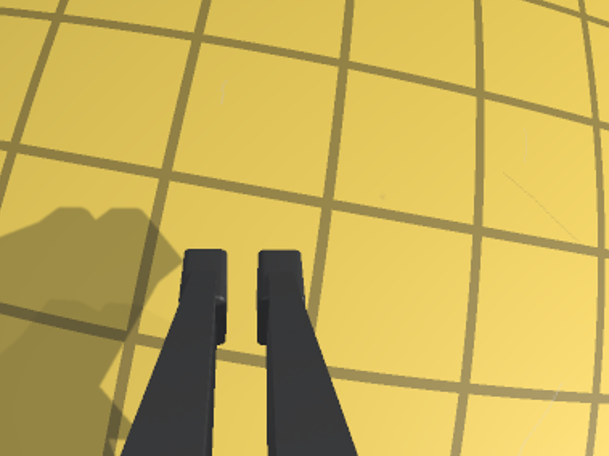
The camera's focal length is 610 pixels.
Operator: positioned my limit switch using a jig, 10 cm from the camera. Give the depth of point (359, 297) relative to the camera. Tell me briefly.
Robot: Roughly 20 cm.
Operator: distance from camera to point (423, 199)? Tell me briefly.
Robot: The depth is 21 cm.
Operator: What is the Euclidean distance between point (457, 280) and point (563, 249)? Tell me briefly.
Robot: About 5 cm apart.
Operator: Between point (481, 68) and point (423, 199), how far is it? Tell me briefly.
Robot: ~6 cm
